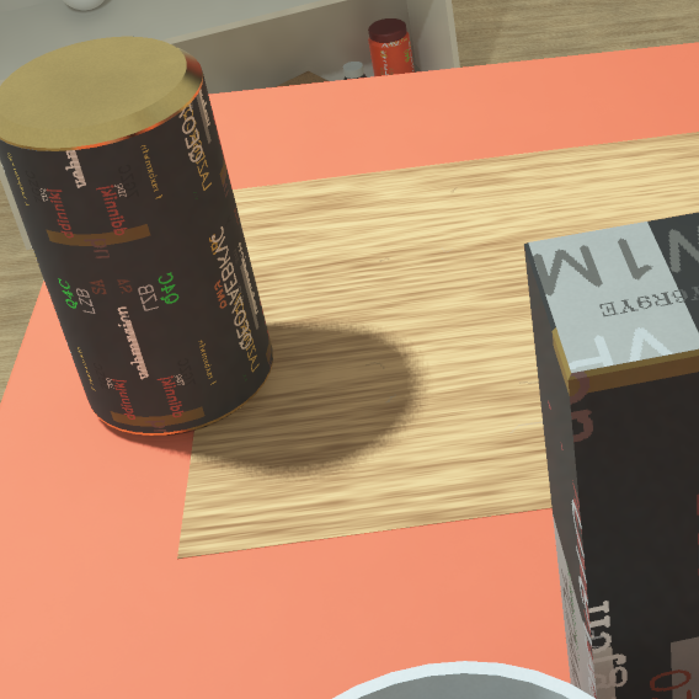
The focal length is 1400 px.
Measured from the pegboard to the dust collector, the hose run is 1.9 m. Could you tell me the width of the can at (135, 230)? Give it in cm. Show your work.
Depth: about 44.8 cm
Opposite edges: (41, 270), (234, 200)
Size in the image = sqrt((234 - 41)^2 + (270 - 200)^2) = 205 px
True size = depth * size in the image / focal length = 44.8 * 205 / 1400 = 6.6 cm
